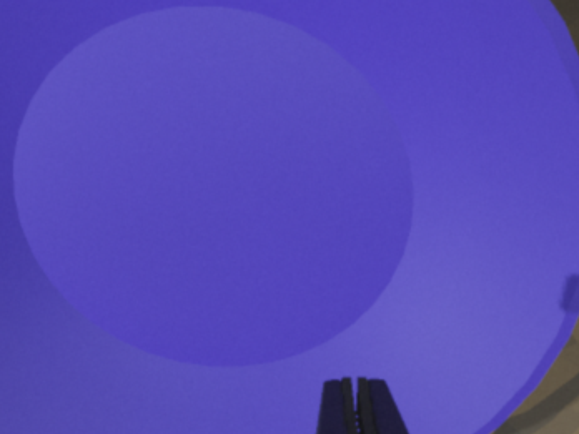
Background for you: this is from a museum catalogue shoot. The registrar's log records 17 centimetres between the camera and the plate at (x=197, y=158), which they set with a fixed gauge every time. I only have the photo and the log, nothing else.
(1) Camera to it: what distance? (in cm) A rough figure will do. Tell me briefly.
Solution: 17 centimetres.
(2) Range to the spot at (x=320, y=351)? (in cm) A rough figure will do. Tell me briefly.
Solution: The camera is 19 centimetres from the spot at (x=320, y=351).
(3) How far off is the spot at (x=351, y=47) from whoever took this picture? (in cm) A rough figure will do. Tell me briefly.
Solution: That's 16 centimetres.
